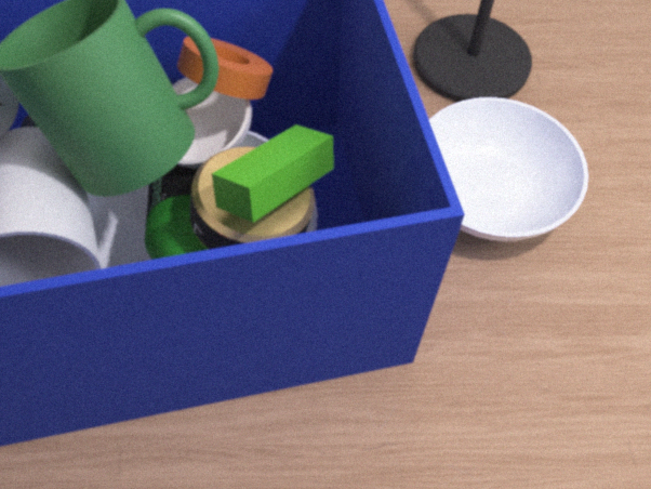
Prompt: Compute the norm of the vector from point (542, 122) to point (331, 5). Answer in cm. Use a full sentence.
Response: The distance from point (542, 122) to point (331, 5) is 22.9 cm.

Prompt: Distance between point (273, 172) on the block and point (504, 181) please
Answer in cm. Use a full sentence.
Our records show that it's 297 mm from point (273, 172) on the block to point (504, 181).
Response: As the crow flies, point (273, 172) on the block to point (504, 181) is 29.7 cm.

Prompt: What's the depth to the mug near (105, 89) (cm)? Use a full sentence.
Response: Measured from the camera, the mug near (105, 89) is 39.6 cm away.

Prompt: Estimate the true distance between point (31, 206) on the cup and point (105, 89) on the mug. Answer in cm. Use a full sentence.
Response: Point (31, 206) on the cup and point (105, 89) on the mug are 8.6 cm apart.

